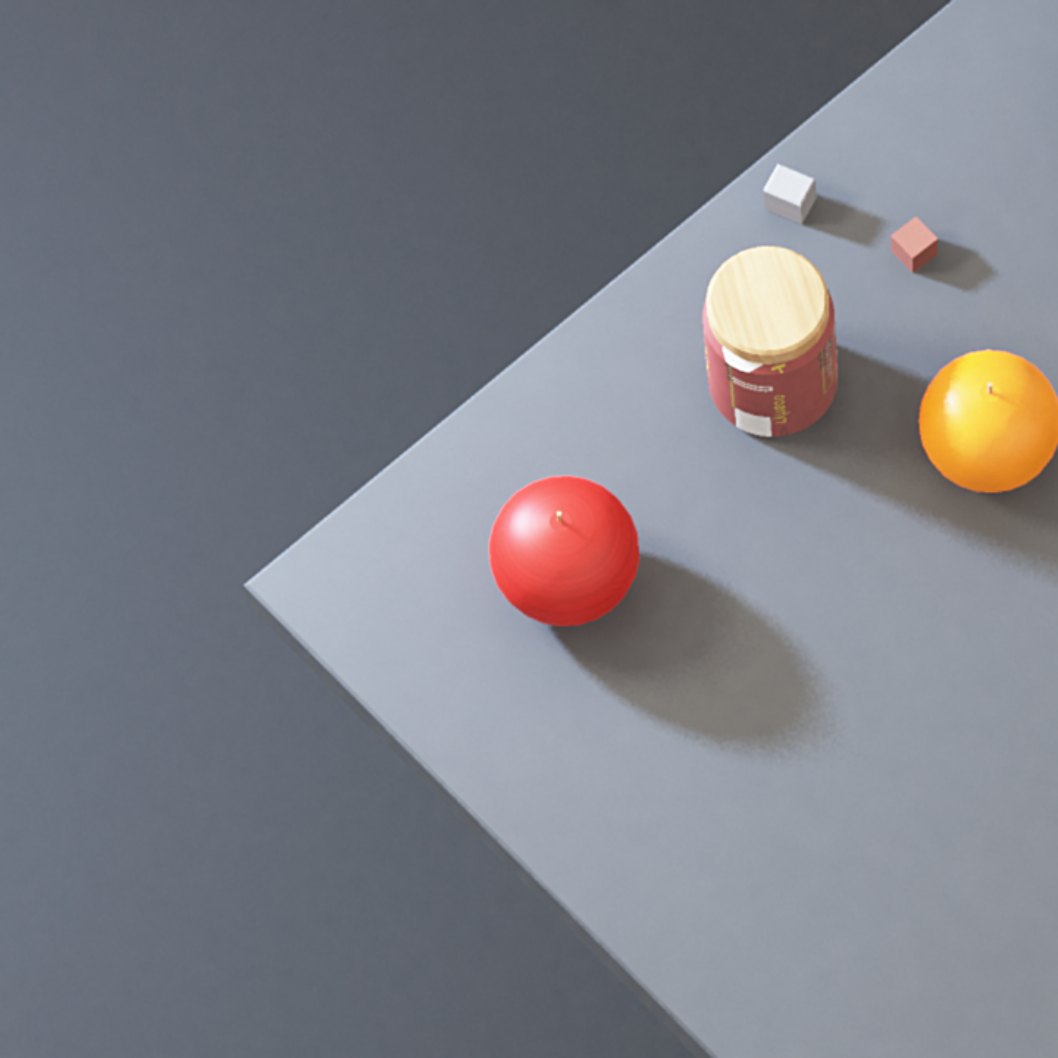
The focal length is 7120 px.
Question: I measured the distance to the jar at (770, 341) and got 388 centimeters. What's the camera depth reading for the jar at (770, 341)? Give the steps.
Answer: Distance from the camera = 388.0 cm (your figure)
Answer: 388.0 cm
